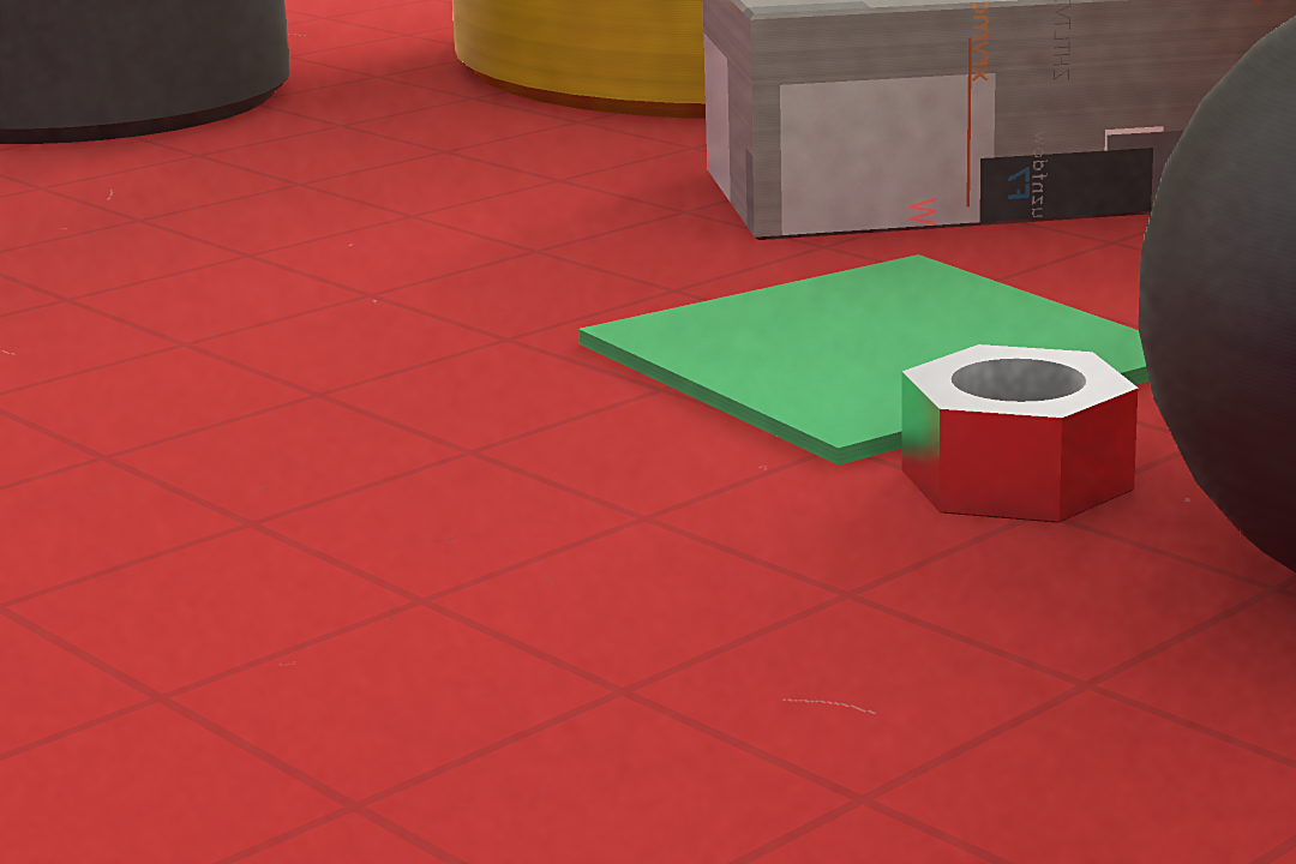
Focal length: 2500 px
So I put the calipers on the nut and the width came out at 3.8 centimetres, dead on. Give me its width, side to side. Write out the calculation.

Actual size = 3.8 cm (given)
So the width is 3.8 cm.
